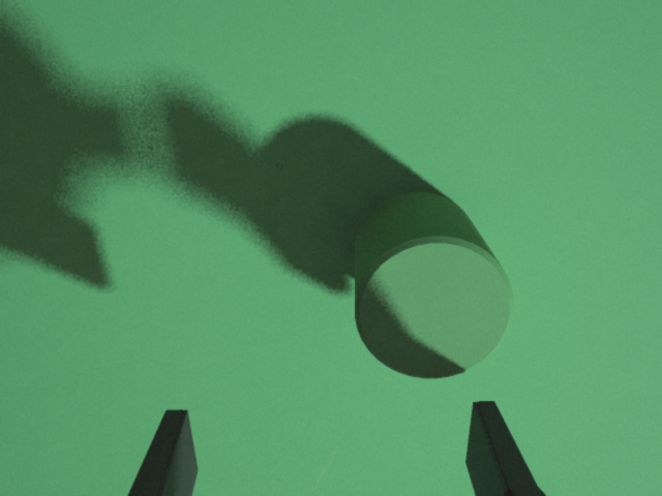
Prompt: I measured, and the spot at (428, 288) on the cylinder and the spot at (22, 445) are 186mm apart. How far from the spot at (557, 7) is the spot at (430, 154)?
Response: approximately 55mm

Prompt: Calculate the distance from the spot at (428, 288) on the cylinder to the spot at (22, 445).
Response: 186mm

